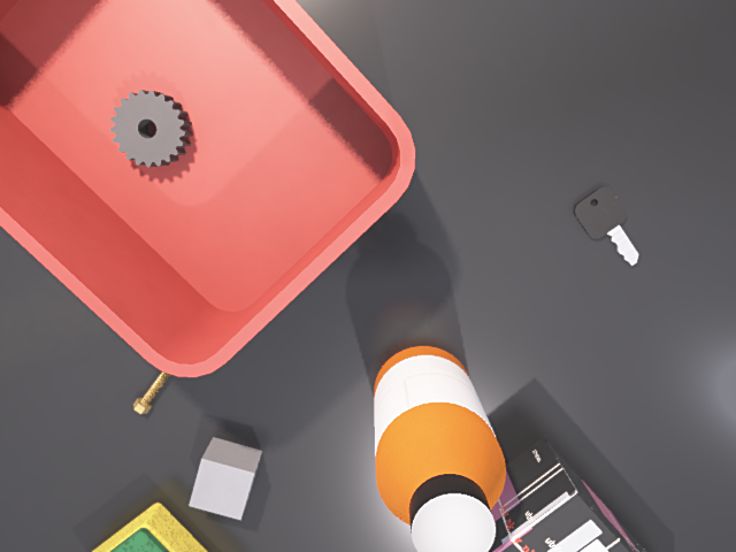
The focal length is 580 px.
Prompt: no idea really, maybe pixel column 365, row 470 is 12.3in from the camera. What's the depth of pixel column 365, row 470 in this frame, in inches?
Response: approx. 13.3in

